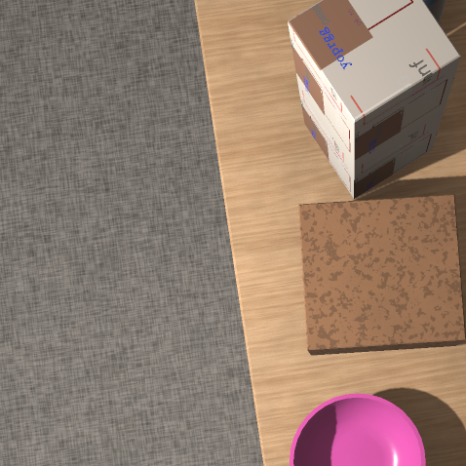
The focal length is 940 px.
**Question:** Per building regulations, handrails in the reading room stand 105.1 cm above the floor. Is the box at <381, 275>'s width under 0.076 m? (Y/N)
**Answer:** N

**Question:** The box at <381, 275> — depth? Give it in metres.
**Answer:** 0.651 m

